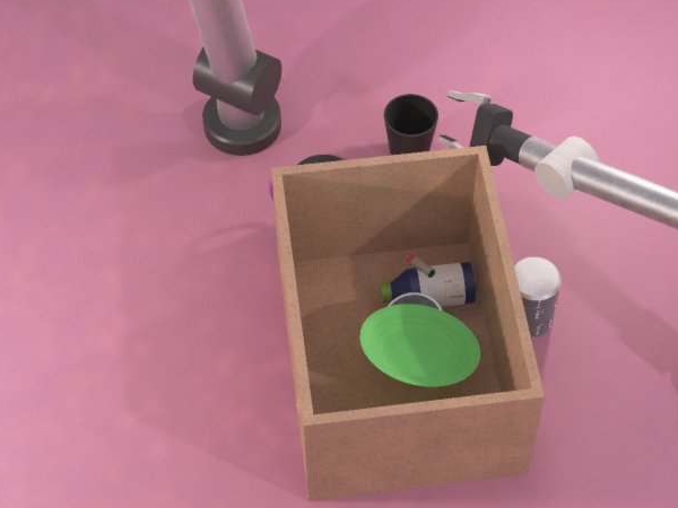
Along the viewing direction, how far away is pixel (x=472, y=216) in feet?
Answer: approx. 7 ft
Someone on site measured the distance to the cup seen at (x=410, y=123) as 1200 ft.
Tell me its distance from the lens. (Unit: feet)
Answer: About 7.5 ft, going by the photo. Is 1200 ft a typo?
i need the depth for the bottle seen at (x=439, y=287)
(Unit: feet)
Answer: approx. 6.8 ft
